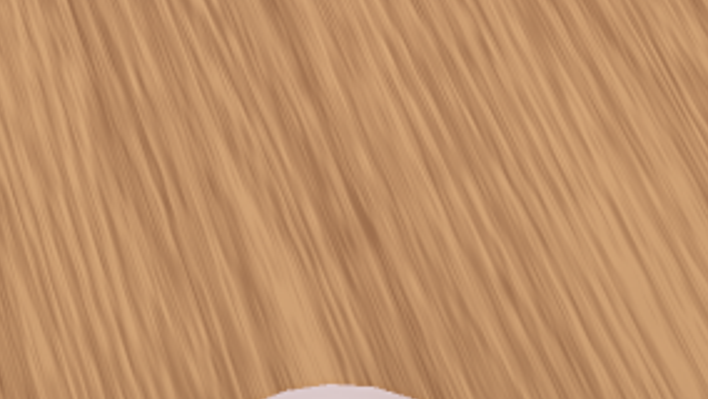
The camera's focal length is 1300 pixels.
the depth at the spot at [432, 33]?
The camera is 0.281 meters from the spot at [432, 33].
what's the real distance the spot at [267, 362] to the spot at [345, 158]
approx 0.046 meters
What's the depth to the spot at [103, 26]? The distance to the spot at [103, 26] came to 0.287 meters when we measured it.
Depth: 0.287 meters.
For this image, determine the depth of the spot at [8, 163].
It's 0.277 meters away.
